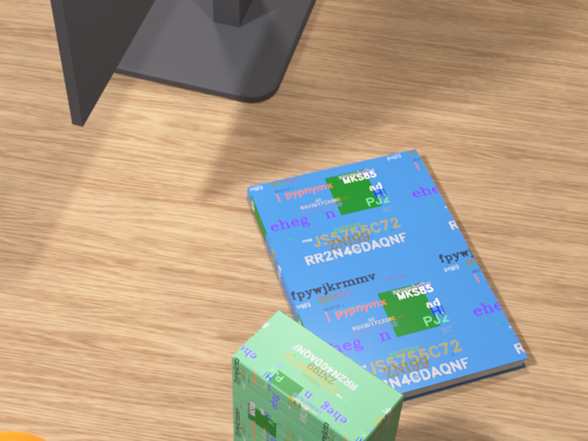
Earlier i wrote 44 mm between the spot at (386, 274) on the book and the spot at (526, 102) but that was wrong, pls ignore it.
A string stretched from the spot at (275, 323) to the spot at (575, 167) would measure 416 mm.
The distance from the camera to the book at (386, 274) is 839 mm.
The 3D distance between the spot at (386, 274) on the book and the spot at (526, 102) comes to 243 mm.
